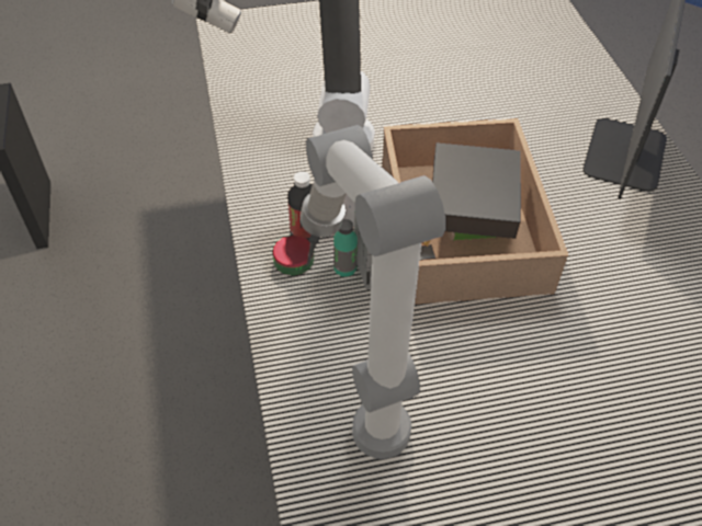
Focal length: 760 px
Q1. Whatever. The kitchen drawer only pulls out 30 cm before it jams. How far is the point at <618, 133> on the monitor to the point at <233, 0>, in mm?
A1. 2265 mm.

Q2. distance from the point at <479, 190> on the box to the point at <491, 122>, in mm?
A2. 234 mm.

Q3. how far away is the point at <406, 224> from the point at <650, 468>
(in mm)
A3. 725 mm.

